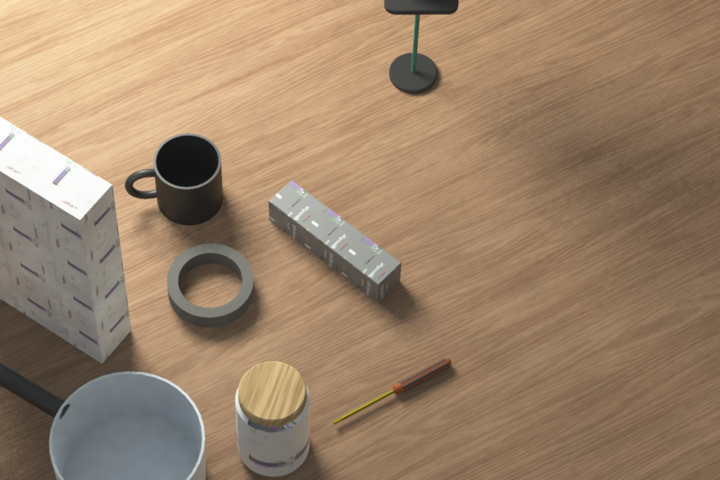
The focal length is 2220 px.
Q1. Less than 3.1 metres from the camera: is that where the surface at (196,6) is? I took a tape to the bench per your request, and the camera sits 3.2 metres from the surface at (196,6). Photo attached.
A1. Nope

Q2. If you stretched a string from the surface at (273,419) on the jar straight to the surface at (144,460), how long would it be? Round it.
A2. ~0.2 metres

